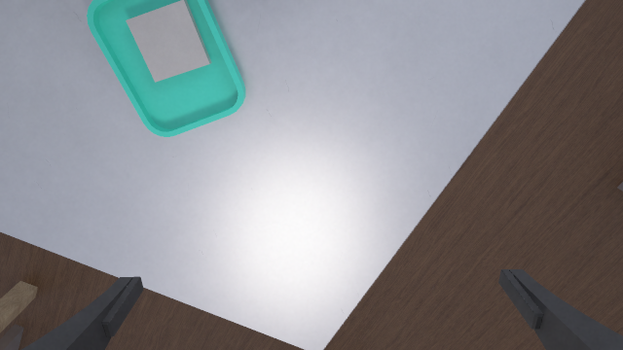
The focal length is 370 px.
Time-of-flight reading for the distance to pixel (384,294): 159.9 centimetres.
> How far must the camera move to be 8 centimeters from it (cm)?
151.9 centimeters
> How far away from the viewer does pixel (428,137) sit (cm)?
Approx. 34.9 centimeters
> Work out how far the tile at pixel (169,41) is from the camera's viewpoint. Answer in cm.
Approx. 30.9 centimeters
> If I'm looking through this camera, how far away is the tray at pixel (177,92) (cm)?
Approx. 33.3 centimeters
